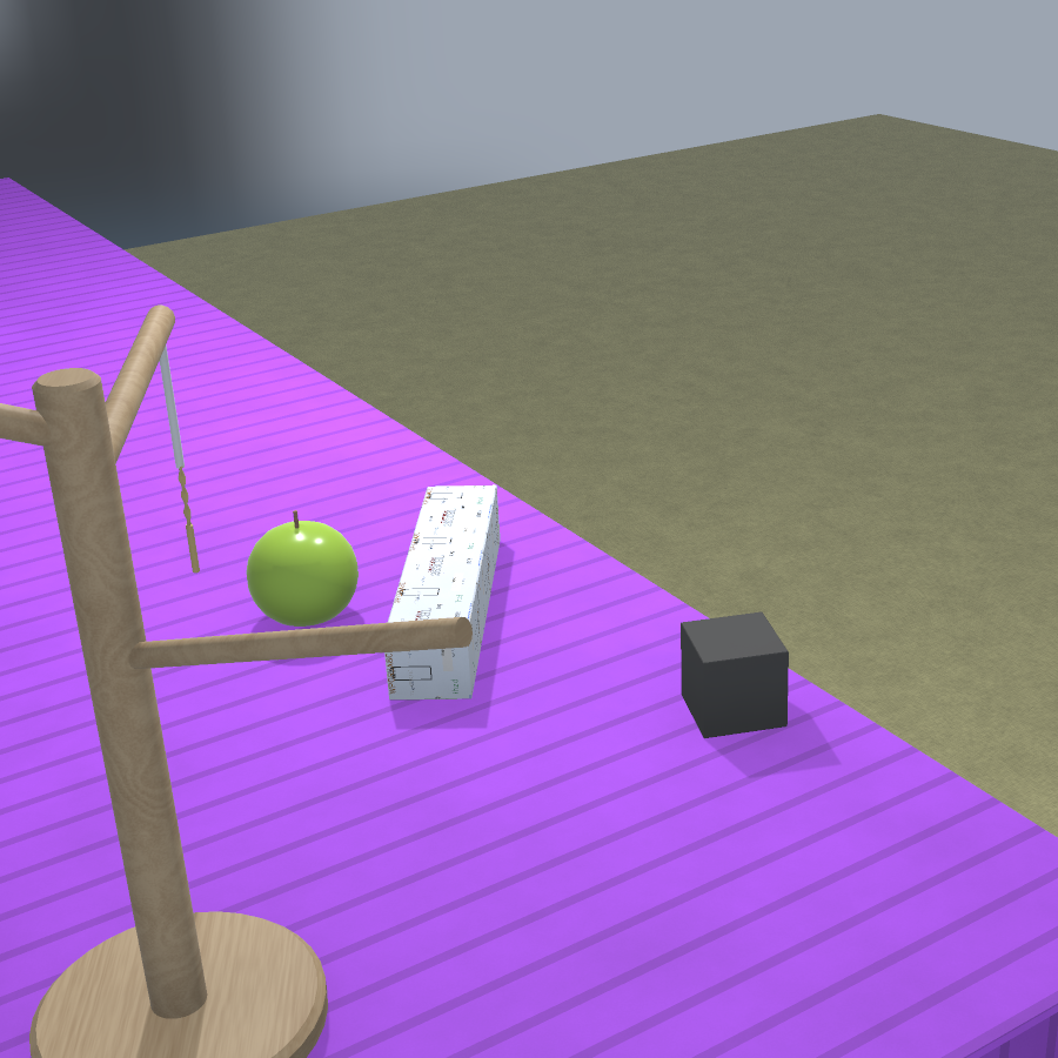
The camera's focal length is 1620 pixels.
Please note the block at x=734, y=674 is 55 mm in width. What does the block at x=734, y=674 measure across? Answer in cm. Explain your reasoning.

Physical span = 5.5 cm (from the question)
So the width is 5.5 cm.
